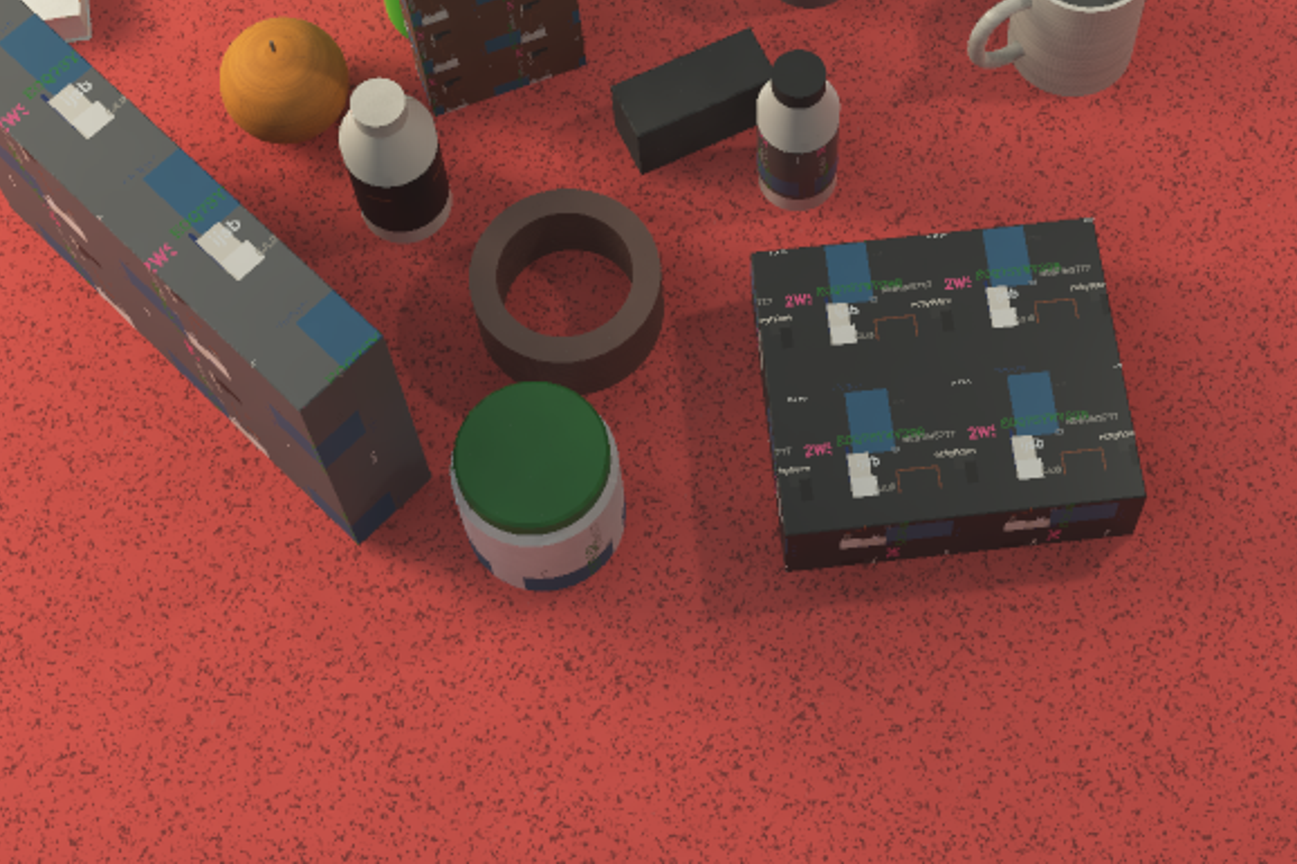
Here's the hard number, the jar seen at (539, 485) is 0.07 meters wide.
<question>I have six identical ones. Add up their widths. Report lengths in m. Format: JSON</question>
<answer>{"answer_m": 0.42}</answer>
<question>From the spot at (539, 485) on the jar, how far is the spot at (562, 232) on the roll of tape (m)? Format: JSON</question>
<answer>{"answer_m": 0.16}</answer>
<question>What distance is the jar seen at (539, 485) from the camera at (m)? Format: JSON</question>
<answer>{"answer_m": 1.09}</answer>
